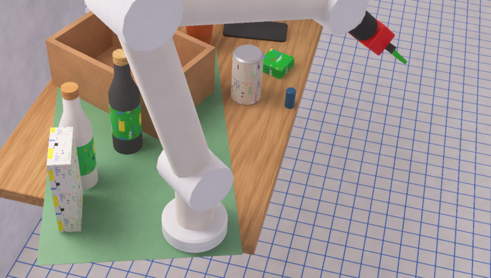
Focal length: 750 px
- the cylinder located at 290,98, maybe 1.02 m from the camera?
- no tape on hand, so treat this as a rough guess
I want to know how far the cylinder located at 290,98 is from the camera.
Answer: It's 1.62 m away.
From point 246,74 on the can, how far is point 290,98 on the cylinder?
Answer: Straight line: 0.11 m.
